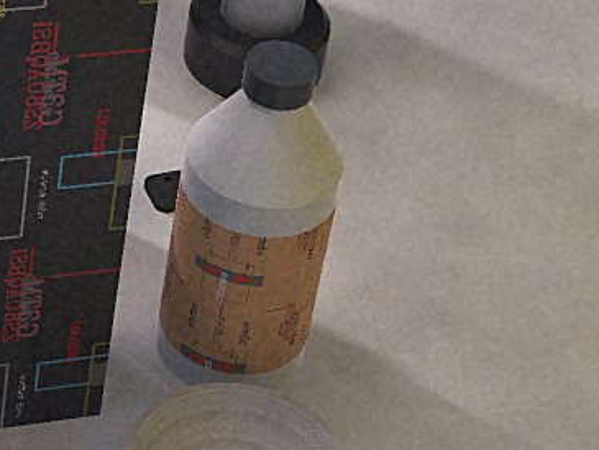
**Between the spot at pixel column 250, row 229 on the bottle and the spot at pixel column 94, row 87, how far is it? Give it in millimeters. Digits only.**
116

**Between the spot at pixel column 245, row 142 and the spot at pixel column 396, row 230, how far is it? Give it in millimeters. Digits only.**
194

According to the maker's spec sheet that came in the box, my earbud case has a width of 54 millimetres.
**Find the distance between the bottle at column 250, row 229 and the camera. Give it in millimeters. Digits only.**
997

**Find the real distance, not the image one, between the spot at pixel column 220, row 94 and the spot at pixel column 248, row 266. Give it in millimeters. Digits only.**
220

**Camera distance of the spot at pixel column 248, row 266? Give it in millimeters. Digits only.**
1011

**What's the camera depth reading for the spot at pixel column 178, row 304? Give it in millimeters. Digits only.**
1046

